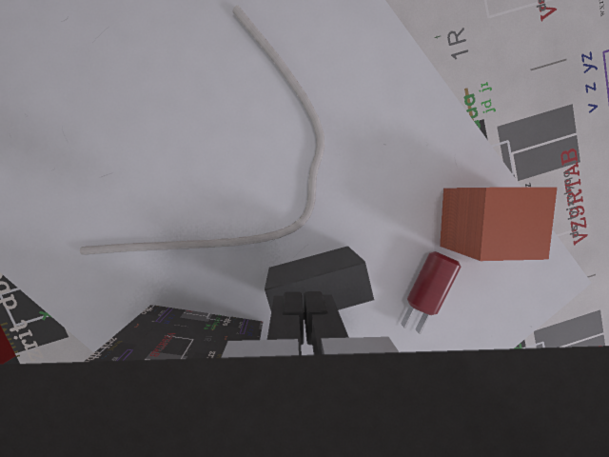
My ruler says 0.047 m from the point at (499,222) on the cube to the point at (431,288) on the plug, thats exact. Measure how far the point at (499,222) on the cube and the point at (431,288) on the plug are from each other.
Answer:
No need to estimate: it's 0.047 m.
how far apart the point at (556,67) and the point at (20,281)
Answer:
It comes to 0.314 m.
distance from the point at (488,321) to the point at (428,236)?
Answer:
I get 0.068 m.
